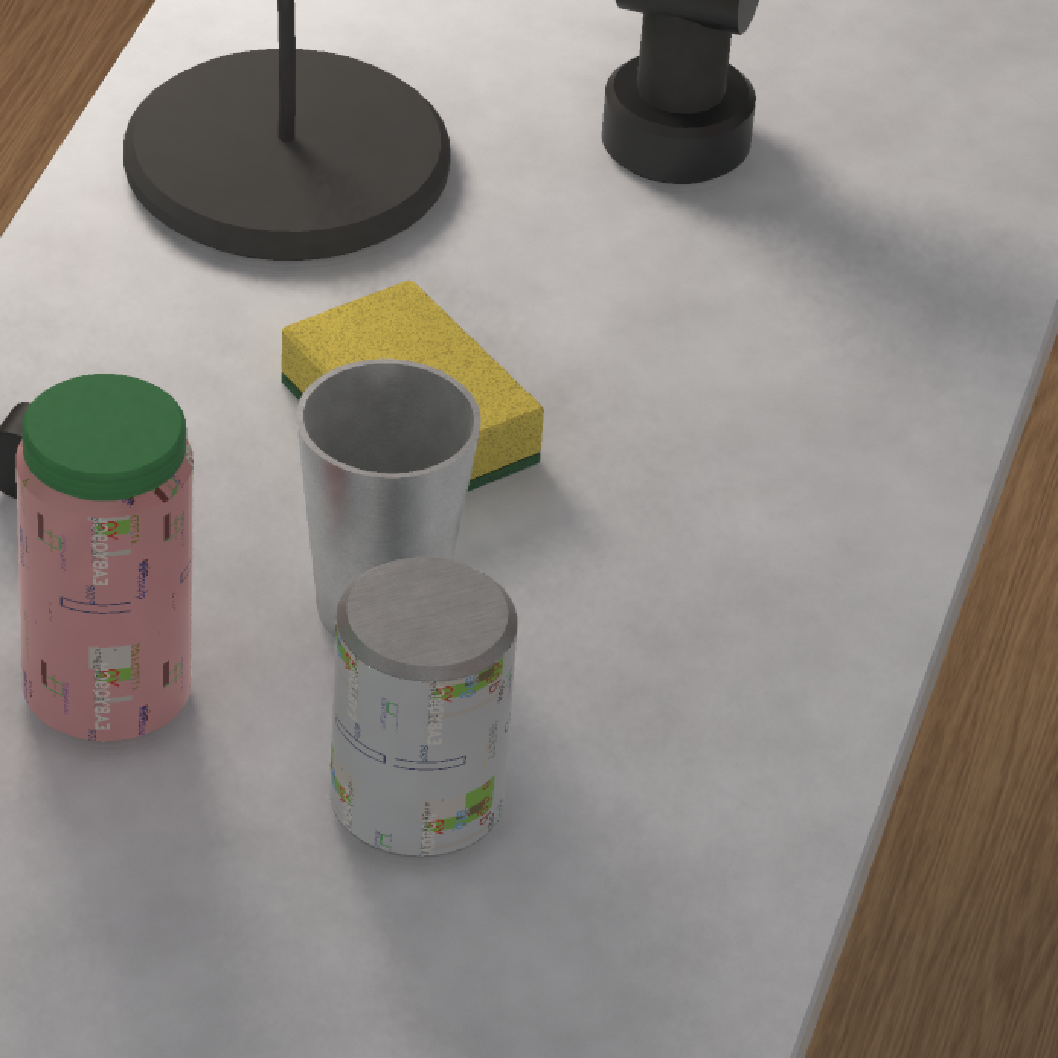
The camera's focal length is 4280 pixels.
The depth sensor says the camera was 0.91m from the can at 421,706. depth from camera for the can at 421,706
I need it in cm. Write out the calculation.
Distance = 91.0 cm, as given
Answer: 91.0 cm
